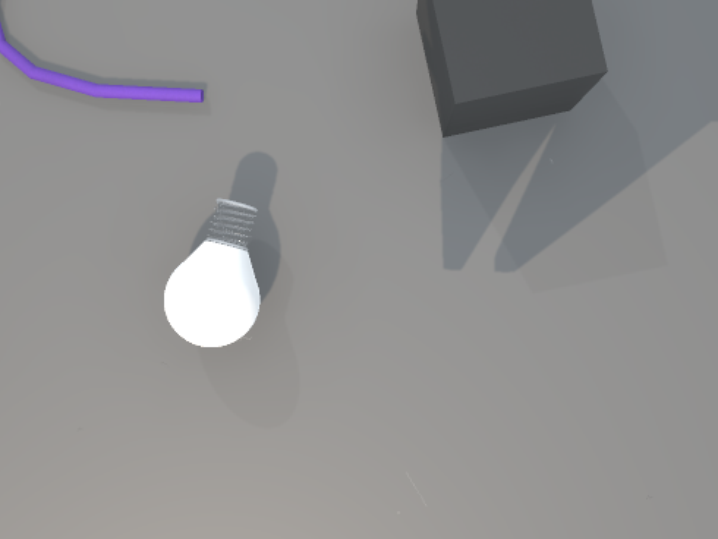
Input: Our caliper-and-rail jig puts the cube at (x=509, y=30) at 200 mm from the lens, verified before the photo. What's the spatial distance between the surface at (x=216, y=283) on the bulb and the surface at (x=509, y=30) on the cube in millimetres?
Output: 101 mm
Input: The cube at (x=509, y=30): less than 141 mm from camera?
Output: No
